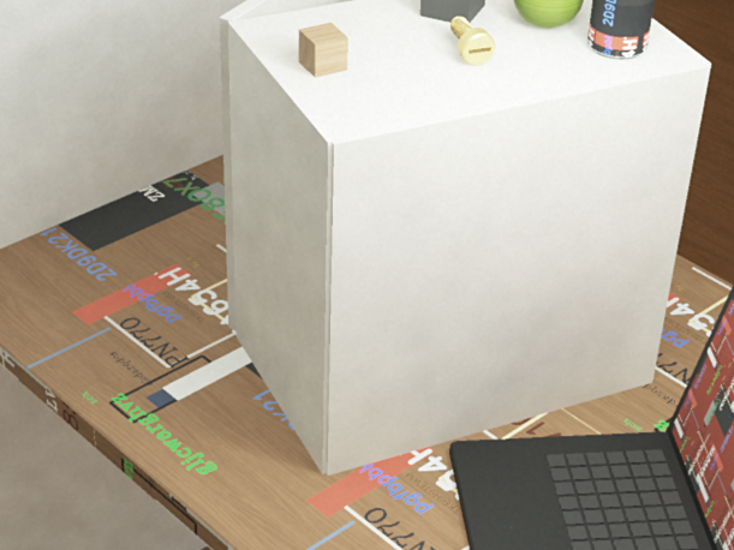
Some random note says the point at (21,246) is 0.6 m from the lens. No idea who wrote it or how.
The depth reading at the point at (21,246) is 1.7 m.
